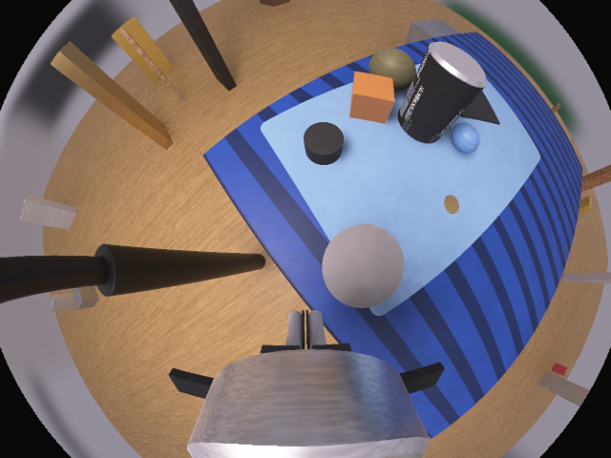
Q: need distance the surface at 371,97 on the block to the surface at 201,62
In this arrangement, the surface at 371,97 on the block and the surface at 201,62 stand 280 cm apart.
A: 280 cm.
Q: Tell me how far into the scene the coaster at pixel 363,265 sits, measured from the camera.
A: 24 cm.
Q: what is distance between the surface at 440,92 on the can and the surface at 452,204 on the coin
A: 16 cm.
